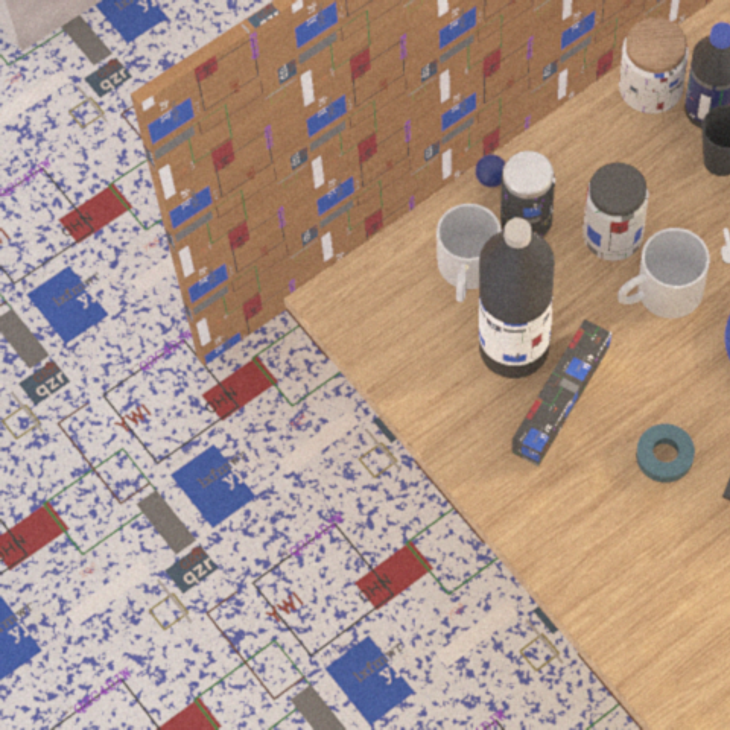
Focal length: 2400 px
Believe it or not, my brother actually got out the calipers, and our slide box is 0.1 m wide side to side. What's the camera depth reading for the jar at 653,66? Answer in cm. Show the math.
Physical size ≈ 12.4 cm
Edge pixels: (646, 111), (660, 19)
Size in pixels = sqrt((660 - 646)^2 + (111 - 19)^2) = 93 px
Depth = focal length * physical size / size in pixels = 2400 * 12.4 / 93 = 320.0 cm
